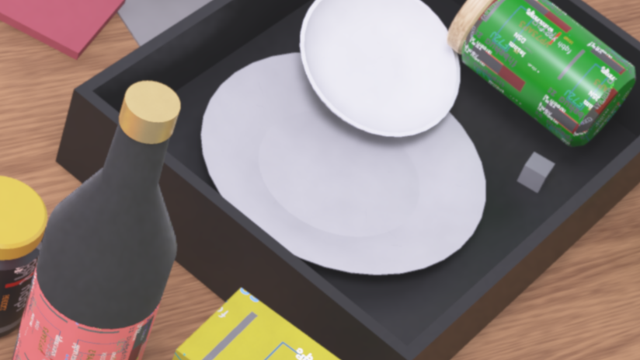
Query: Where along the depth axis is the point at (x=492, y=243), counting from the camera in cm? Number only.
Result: 148.4
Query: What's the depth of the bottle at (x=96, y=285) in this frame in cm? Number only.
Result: 112.4
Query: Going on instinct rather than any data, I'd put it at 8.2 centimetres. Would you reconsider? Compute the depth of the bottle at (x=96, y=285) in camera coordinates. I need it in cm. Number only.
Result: 112.4
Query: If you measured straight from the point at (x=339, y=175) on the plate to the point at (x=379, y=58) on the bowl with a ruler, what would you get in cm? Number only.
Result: 11.2
